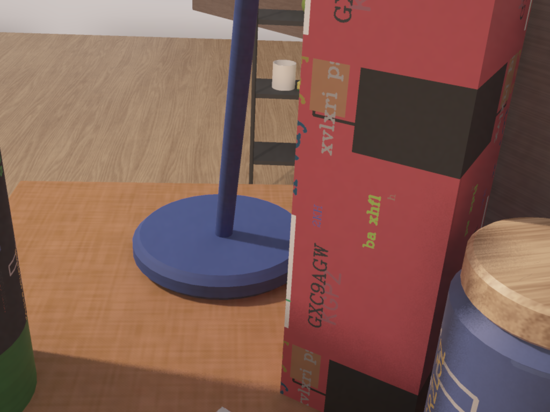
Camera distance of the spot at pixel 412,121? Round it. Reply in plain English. The spot at pixel 412,121 has a depth from the camera of 24 cm.
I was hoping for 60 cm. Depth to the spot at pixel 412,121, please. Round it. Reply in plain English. The camera is separated from the spot at pixel 412,121 by 24 cm.
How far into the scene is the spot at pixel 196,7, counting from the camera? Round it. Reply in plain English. The camera sees the spot at pixel 196,7 at a depth of 544 cm.
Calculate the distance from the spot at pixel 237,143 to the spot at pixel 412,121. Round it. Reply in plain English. A straight line from the spot at pixel 237,143 to the spot at pixel 412,121 would be 16 cm long.
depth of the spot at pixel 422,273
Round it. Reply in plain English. The spot at pixel 422,273 has a depth from the camera of 26 cm.
